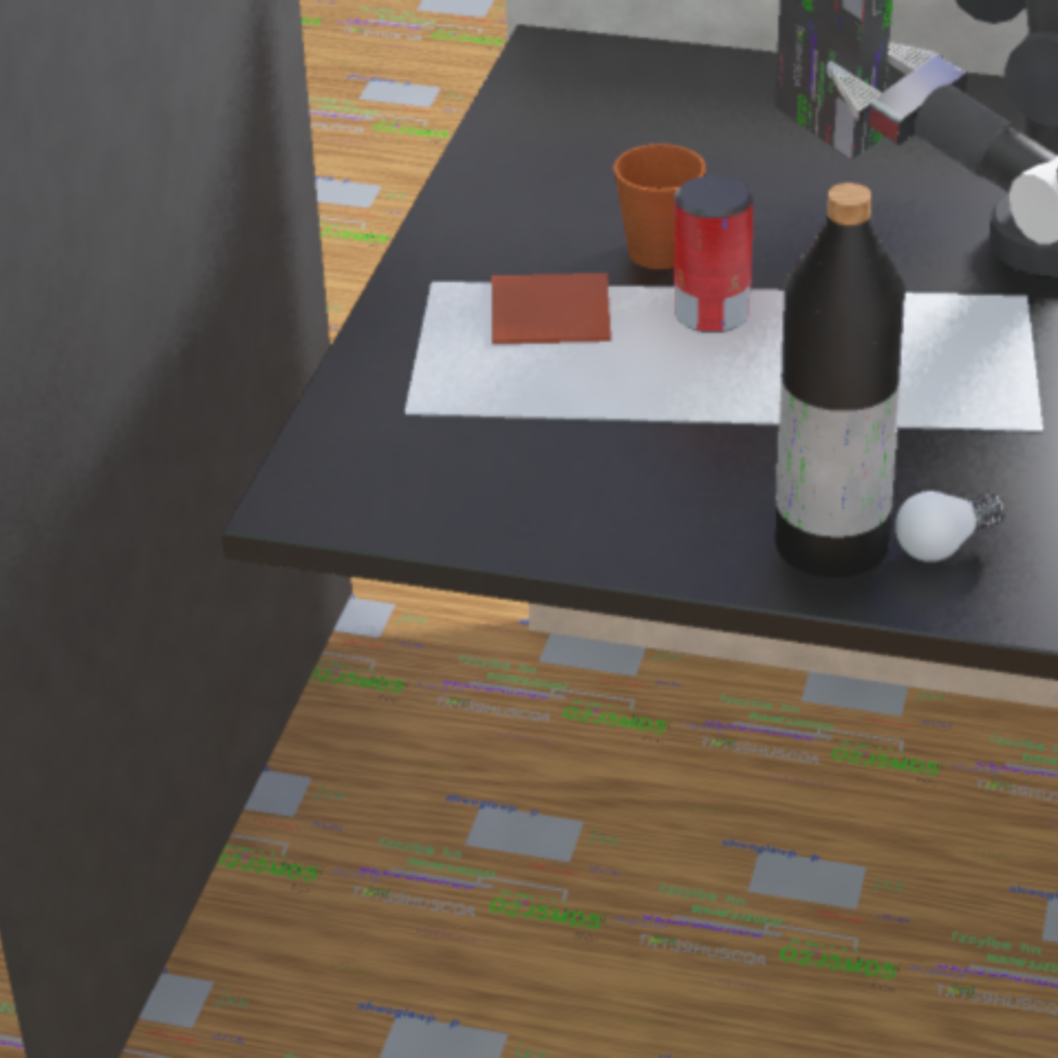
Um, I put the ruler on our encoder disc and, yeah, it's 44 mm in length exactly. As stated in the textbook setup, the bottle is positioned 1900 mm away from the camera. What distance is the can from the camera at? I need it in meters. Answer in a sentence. That's 2.21m.
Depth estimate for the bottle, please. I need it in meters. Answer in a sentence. The depth is 1.9m.
